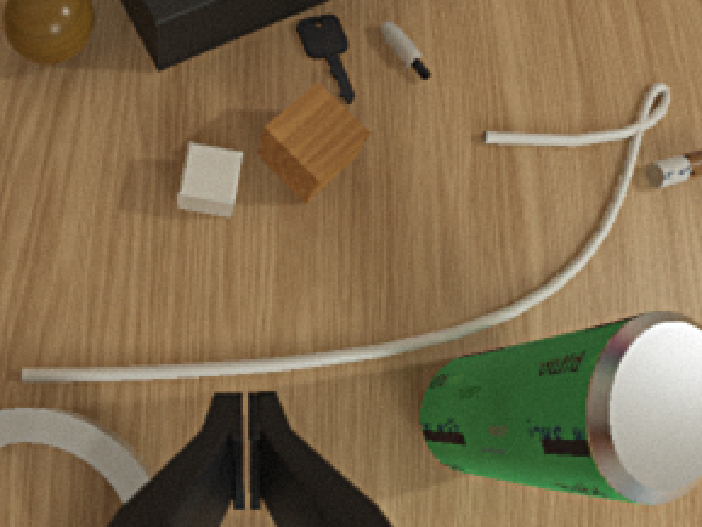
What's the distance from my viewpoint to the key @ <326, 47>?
Approximately 12 inches
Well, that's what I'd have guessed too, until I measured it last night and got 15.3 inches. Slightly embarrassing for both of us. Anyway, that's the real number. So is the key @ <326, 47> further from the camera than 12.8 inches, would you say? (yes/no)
Yes
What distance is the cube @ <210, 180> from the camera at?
Approximately 12.9 inches
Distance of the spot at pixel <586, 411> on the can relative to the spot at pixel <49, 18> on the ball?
Approximately 12.2 inches
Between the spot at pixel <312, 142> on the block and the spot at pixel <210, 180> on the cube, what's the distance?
Approximately 2.2 inches
